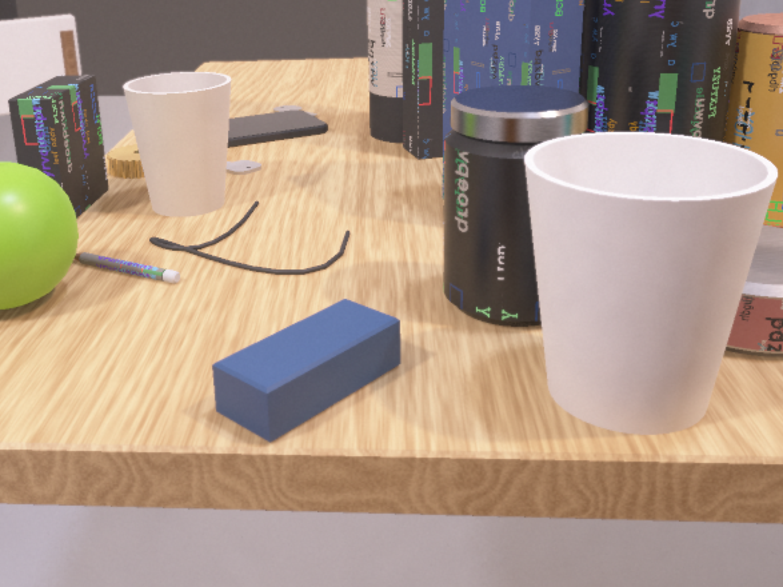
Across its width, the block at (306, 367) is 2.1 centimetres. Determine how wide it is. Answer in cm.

From what you told me, 2.1 cm.

